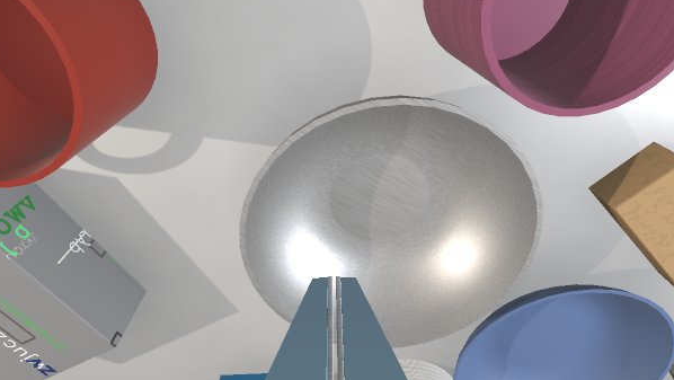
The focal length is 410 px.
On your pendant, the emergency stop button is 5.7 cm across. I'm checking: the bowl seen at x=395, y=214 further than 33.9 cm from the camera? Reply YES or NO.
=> NO
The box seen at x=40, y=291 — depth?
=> 22.8 cm
